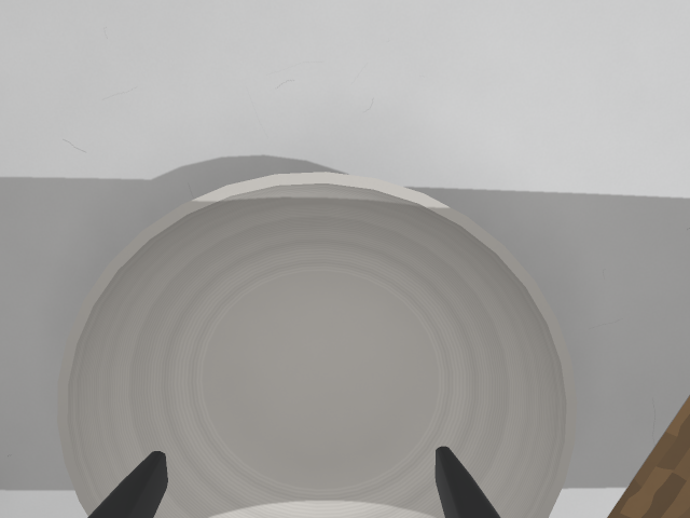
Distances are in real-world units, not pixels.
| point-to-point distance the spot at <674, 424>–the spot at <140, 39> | 138.8 centimetres |
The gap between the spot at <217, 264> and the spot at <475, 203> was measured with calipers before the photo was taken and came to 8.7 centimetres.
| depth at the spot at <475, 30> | 17.1 centimetres |
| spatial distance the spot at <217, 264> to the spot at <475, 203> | 8.7 centimetres |
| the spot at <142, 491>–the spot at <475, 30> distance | 15.6 centimetres |
